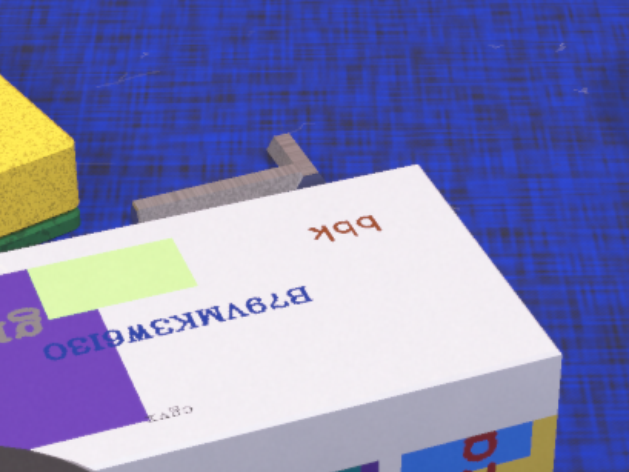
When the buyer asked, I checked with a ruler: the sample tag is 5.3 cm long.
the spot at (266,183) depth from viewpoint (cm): 58.4
